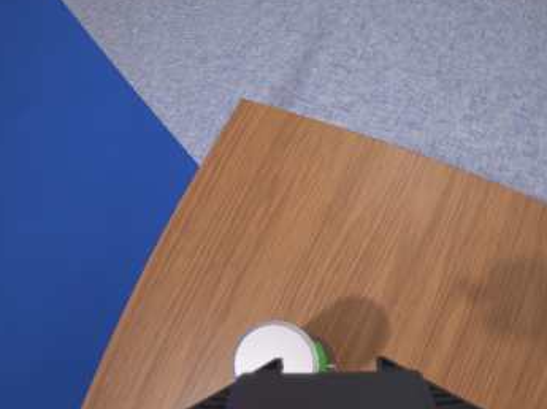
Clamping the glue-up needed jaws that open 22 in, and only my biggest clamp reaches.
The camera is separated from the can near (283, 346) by 11.1 in.
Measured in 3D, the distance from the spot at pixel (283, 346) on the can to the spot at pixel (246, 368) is 1.3 in.
